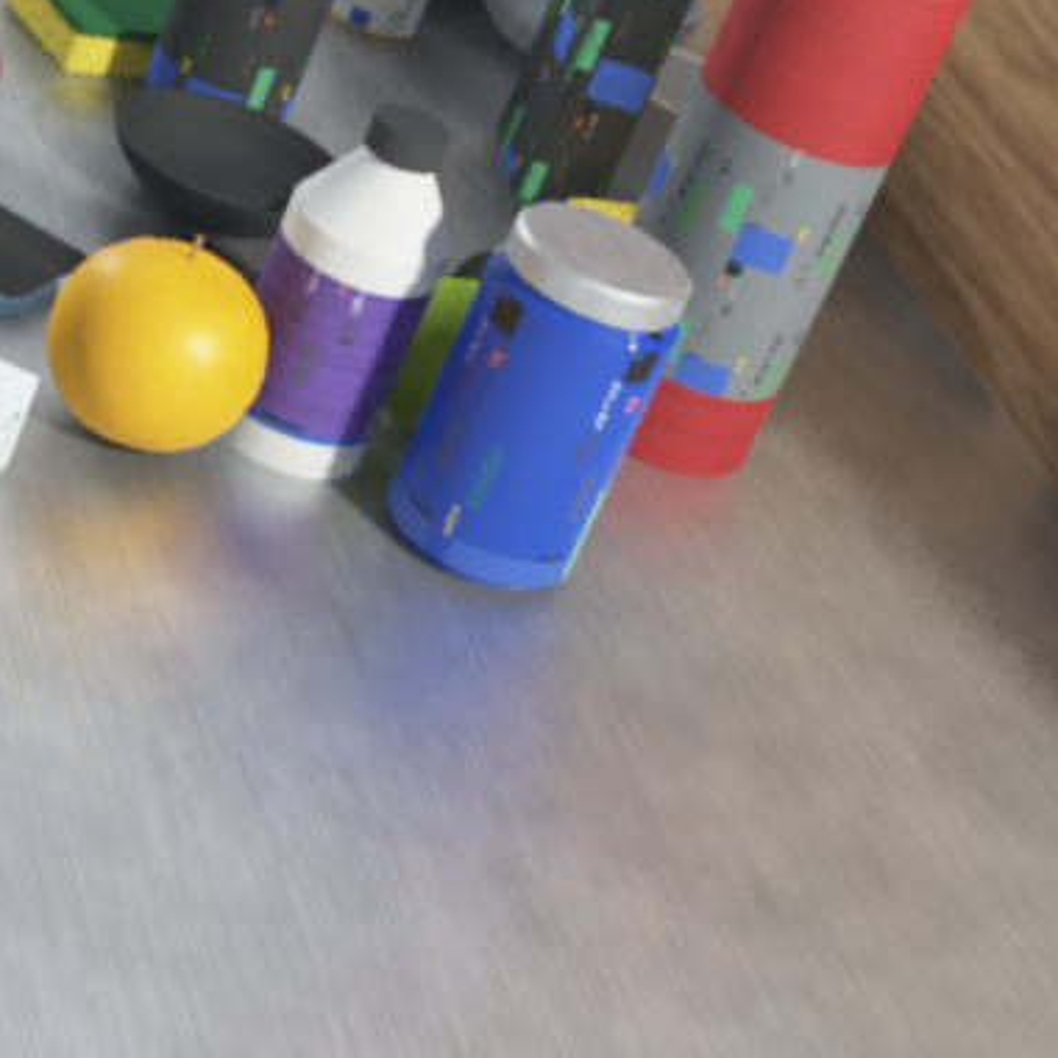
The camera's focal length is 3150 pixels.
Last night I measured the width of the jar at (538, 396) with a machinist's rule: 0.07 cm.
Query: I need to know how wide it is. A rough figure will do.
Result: Roughly 0.07 m. The 0.07 cm figure must have the wrong number or unit.
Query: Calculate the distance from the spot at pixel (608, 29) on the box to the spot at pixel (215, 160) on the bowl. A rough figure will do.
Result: 0.2 m
